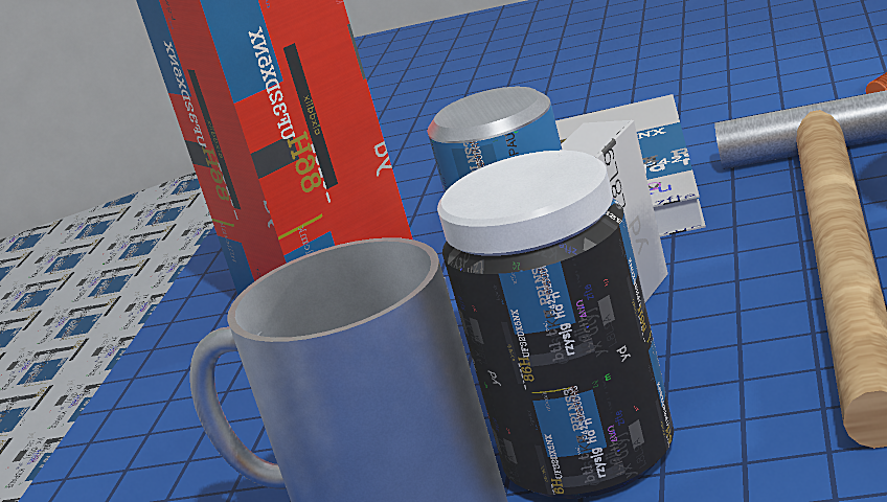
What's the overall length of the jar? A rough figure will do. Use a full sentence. The overall length of the jar works out to 13 centimeters.
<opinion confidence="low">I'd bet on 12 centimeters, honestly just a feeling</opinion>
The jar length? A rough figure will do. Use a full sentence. The true length of the jar, not its pixel size, is 13 centimeters.
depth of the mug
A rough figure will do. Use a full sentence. The mug has a depth from the camera of 54 centimeters.
